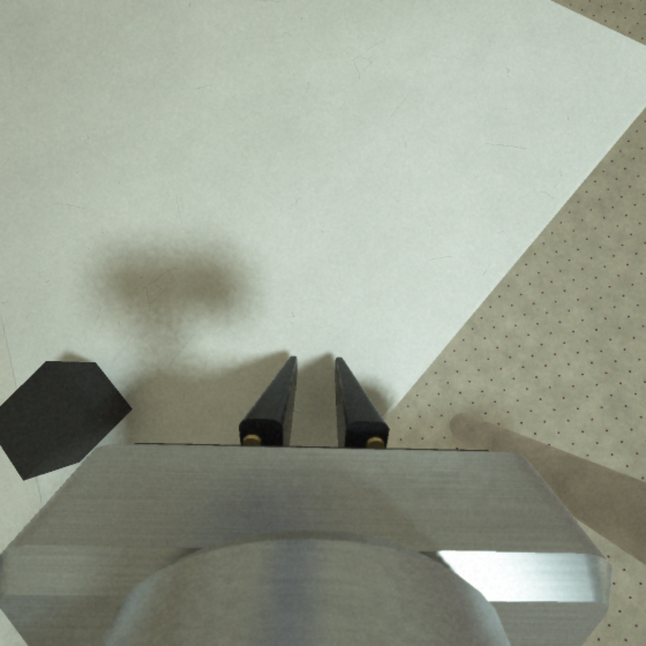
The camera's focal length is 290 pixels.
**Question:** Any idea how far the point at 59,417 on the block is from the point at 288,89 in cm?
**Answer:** 21.9 cm

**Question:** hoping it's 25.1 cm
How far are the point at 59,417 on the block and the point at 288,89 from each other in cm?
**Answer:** 21.9 cm

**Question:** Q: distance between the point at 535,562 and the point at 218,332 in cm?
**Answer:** 15 cm

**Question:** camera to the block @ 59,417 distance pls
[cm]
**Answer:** 13.4 cm

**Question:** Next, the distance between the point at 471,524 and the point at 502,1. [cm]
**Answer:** 27.1 cm

